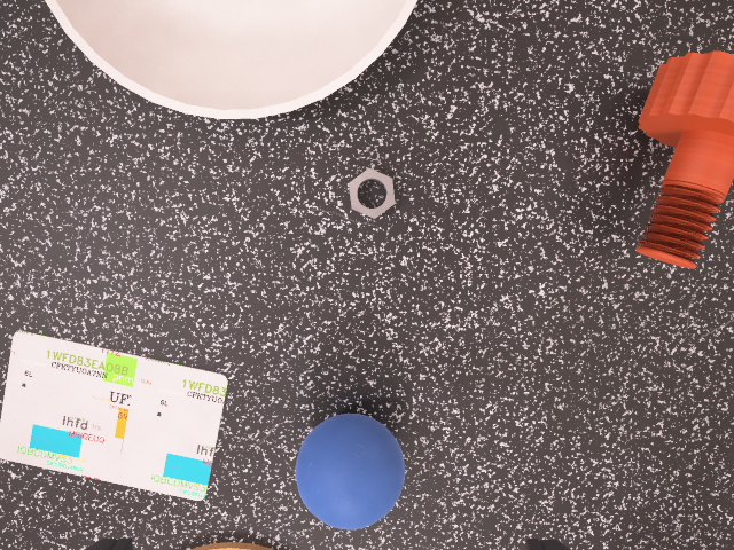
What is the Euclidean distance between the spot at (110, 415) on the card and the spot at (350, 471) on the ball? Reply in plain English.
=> Around 104 millimeters.
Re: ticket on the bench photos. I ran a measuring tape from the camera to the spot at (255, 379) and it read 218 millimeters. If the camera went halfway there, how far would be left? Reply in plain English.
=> Going by the figure you gave, it's 109 millimeters.
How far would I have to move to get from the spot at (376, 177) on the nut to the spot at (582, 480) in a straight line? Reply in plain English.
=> Straight line: 146 millimeters.
